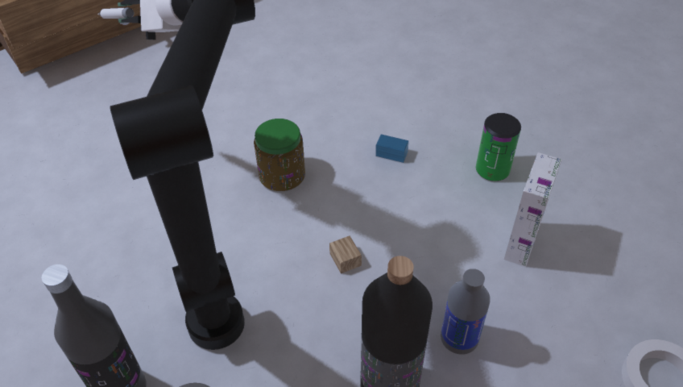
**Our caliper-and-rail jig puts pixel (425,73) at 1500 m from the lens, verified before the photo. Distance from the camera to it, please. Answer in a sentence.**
About 1505 mm, going by the photo. Is 1500 m a typo?

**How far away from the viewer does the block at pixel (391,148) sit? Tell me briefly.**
1305 mm or so.

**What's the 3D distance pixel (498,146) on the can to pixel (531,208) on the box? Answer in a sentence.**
The distance is about 196 mm.

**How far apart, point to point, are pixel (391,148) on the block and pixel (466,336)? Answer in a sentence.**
It's about 431 mm.

